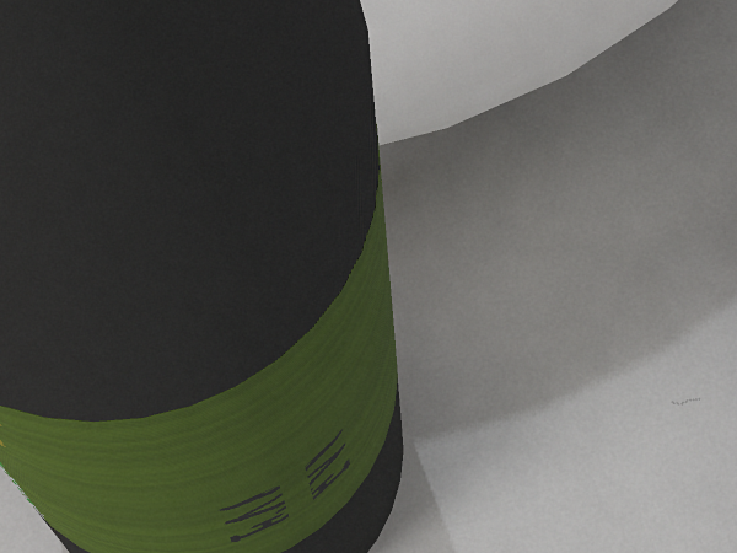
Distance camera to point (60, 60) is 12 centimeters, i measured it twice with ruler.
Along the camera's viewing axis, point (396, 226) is 25 centimeters out.
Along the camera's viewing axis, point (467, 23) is 25 centimeters out.
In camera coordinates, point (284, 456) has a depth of 18 centimeters.
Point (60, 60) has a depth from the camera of 12 centimeters.
